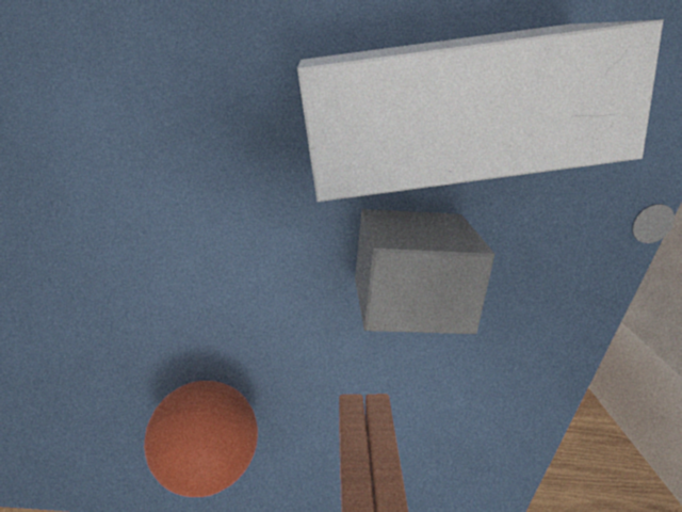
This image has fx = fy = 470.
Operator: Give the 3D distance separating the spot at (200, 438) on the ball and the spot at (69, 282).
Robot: 12 centimeters
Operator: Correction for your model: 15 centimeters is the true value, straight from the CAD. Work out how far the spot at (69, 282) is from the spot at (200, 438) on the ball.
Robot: 15 centimeters
